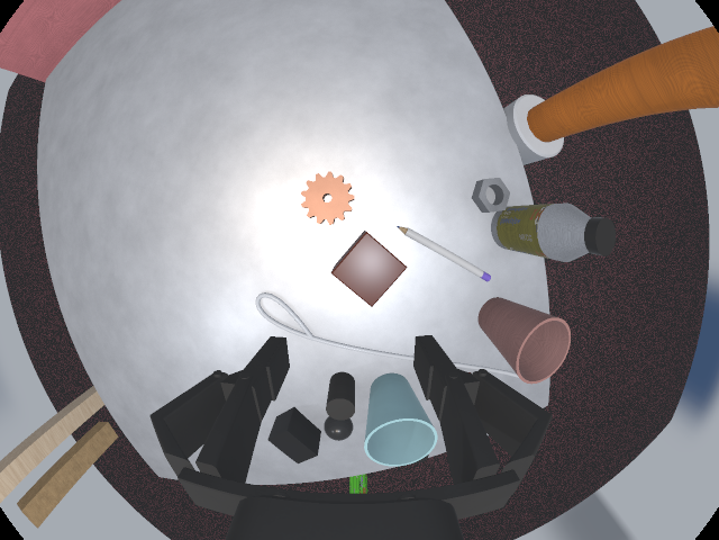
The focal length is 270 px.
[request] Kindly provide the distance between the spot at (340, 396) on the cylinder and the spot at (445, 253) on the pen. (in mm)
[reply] 198 millimetres
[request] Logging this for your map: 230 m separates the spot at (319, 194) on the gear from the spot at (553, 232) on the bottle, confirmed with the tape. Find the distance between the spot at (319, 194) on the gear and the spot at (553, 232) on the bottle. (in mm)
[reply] 230 m can't be right. It looks like about 229 millimetres.
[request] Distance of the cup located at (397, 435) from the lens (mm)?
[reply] 278 millimetres
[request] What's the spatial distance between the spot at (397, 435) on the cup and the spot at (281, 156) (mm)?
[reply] 355 millimetres
